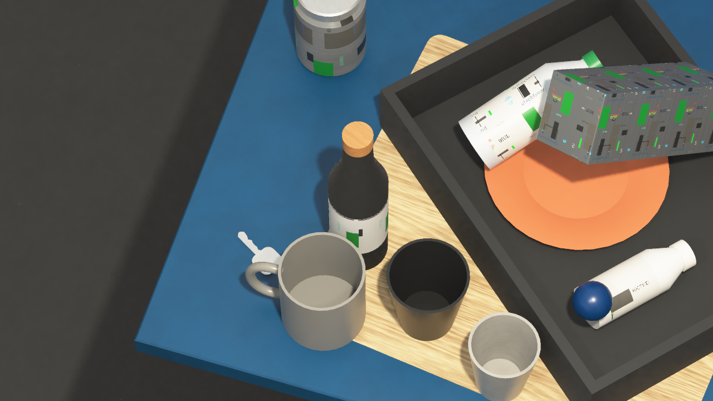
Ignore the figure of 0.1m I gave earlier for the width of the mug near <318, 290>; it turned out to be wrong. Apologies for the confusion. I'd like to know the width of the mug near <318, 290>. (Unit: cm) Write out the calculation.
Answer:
Depth ≈ 224.2 cm
Edges: (281, 313), (365, 268)
Span in the image = √((365 - 281)² + (313 - 268)²) = 95 px
Focal length ≈ 2250 px
Actual span = depth × span in the image / focal length = 224.2 × 95 / 2250 = 9.5 cm
